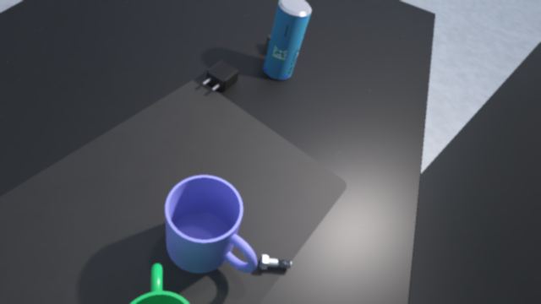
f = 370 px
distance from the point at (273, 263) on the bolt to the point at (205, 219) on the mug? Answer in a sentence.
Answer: The direct distance between the point at (273, 263) on the bolt and the point at (205, 219) on the mug works out to 9.8 centimeters.
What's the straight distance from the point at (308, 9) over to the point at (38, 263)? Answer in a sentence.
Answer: A string stretched from the point at (308, 9) to the point at (38, 263) would measure 48.7 centimeters.
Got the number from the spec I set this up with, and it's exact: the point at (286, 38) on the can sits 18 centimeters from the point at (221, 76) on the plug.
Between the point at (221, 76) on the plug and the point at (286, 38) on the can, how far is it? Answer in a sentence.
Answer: The vector from the point at (286, 38) on the can to the point at (221, 76) on the plug has a length of 18 centimeters.
